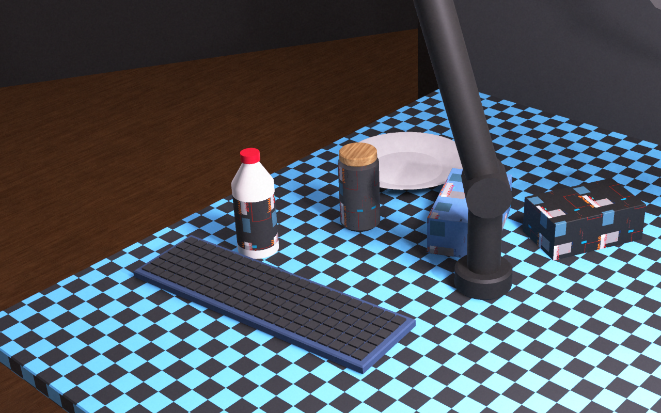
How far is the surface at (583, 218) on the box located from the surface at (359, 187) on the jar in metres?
approx. 0.35m

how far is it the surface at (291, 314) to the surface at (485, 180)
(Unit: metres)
approx. 0.33m

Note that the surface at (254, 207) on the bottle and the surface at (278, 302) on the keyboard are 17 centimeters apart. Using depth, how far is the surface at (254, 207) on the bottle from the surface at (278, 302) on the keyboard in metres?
0.17m

